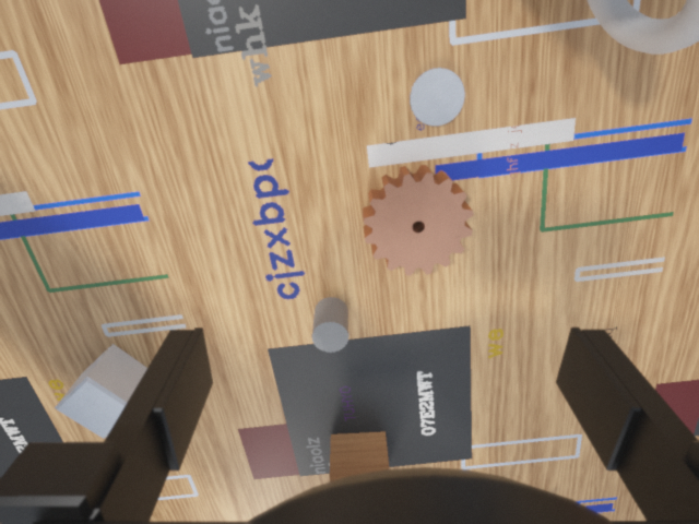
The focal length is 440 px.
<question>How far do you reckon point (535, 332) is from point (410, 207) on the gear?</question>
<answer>112 mm</answer>
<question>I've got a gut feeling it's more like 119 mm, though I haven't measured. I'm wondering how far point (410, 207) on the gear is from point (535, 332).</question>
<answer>112 mm</answer>
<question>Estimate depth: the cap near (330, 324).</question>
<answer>219 mm</answer>
